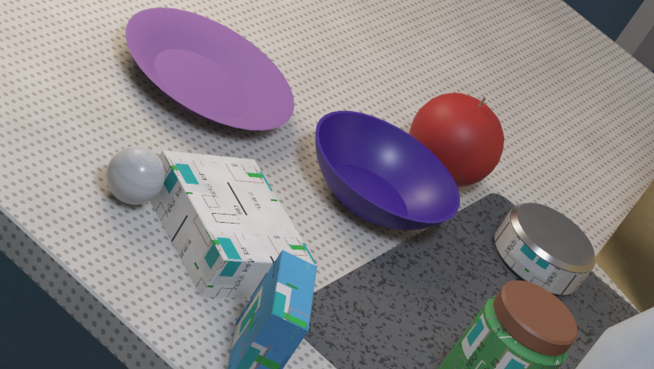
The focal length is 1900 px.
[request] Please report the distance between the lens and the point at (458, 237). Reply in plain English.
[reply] The camera sees the point at (458, 237) at a depth of 63.1 inches.
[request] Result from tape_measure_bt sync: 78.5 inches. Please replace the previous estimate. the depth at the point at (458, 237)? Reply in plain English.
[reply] The z-distance from the camera to the point at (458, 237) is 78.5 inches.
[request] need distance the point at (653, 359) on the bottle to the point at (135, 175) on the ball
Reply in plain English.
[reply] From the point at (653, 359) on the bottle to the point at (135, 175) on the ball it is 20.1 inches.
